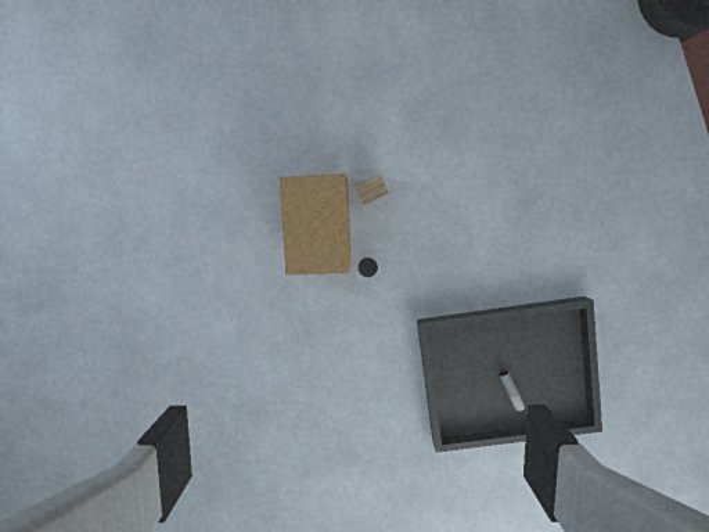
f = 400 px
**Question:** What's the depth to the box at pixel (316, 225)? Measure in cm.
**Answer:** 36.1 cm

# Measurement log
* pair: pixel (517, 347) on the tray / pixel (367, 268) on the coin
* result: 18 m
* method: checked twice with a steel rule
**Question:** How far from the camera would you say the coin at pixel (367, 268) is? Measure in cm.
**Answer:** 42.2 cm

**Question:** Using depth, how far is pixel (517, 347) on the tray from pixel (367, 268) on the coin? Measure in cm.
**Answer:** 18 m can't be right. It looks like about 18.2 cm.

